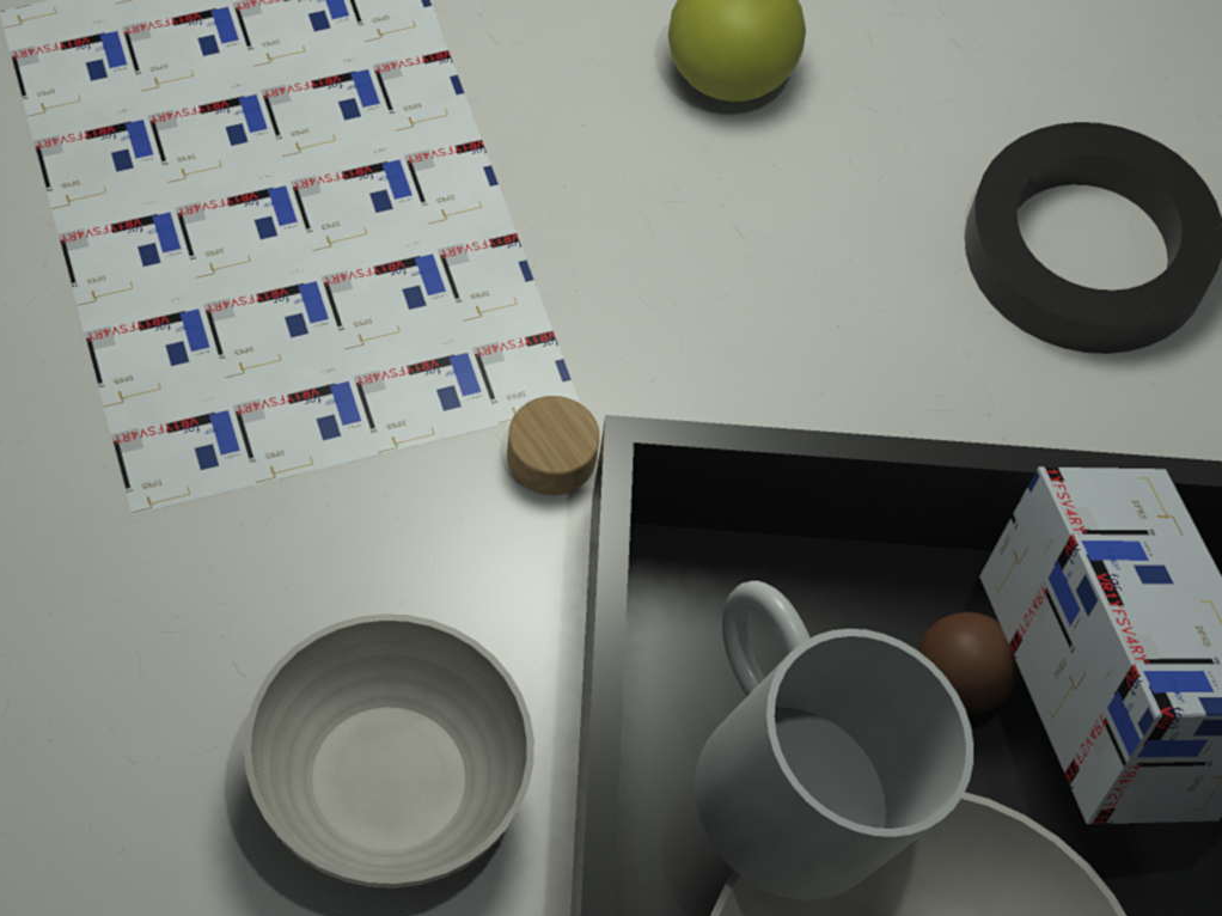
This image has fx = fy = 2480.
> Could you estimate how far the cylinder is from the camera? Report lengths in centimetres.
110.1cm
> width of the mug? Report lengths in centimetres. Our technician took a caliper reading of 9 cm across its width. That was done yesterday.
9cm
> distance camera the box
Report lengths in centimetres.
95.9cm
